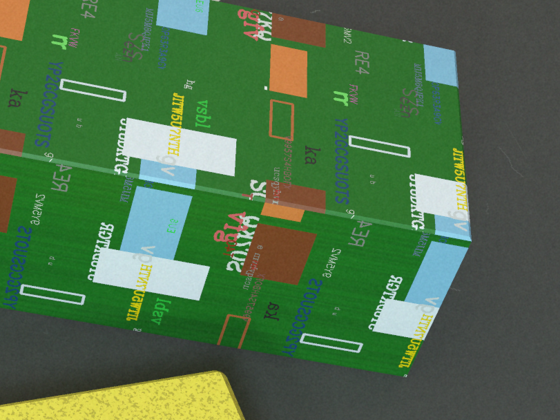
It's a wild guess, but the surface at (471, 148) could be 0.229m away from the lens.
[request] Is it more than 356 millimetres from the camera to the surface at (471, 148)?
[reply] Yep.
